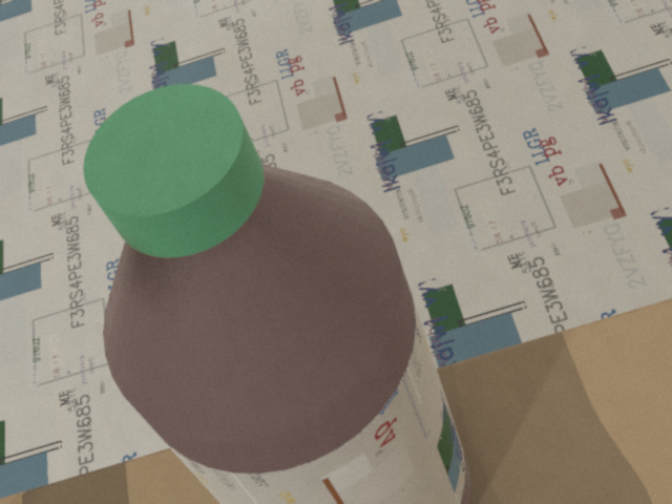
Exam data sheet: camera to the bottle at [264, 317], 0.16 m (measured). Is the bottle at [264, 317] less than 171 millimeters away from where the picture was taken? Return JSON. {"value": true}
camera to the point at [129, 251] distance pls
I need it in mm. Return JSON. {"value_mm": 164}
